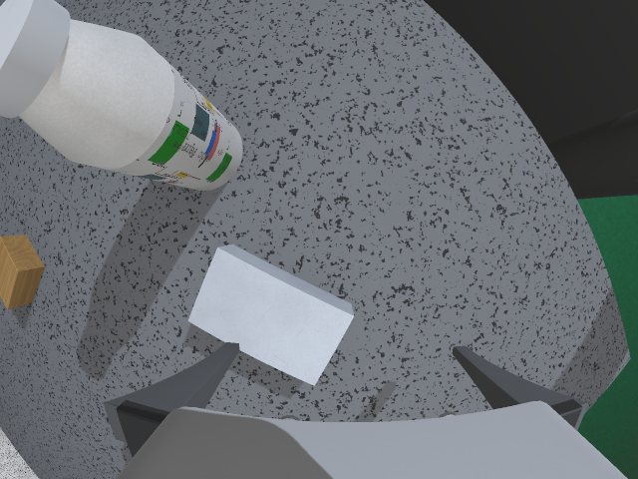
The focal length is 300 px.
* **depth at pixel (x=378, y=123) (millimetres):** 159
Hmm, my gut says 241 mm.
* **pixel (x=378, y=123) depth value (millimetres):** 159
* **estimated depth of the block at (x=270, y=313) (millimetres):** 143
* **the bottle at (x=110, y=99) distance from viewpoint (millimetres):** 58
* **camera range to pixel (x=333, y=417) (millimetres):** 170
